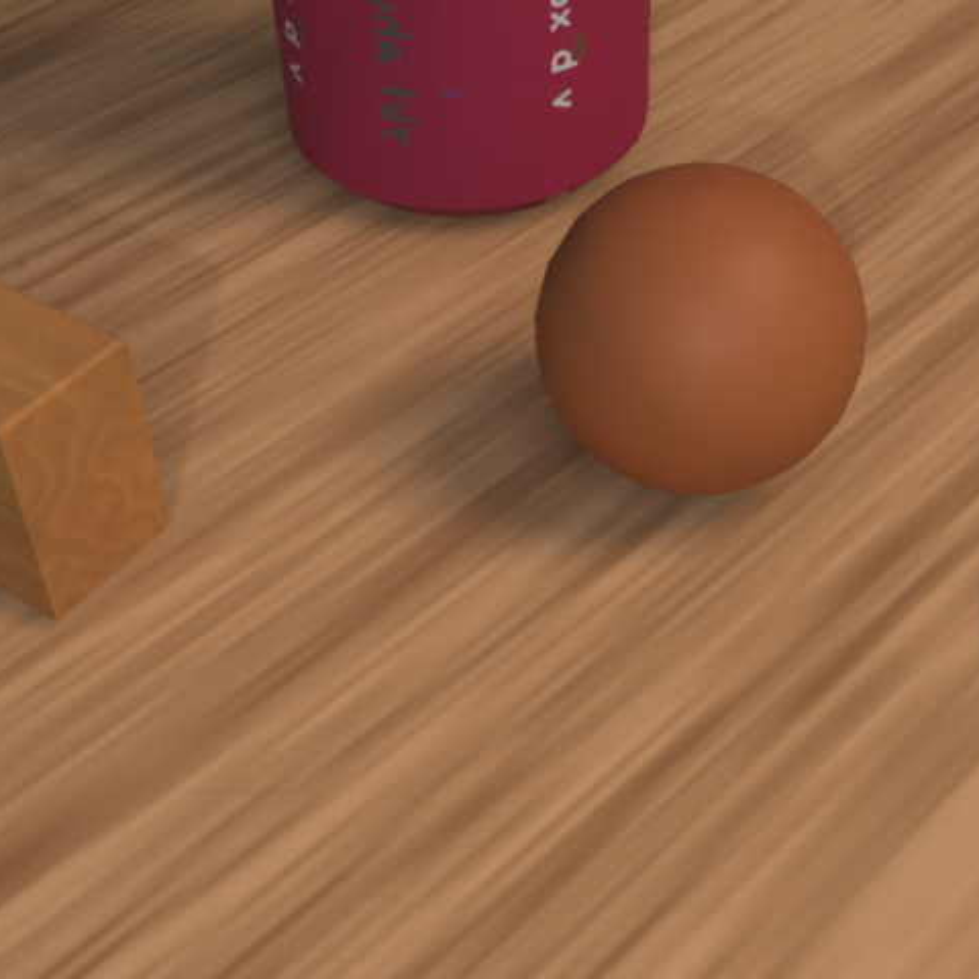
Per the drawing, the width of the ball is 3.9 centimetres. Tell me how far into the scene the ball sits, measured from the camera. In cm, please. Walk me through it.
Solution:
Physical span = 3.9 cm (as stated)
Endpoints: (582, 446), (816, 212)
Span in pixels = √((816 - 582)² + (446 - 212)²) = 331 px
Focal length ≈ 1760 px
Depth = focal length · physical span / span in pixels = 1760 · 3.9 / 331 = 20.7 cm
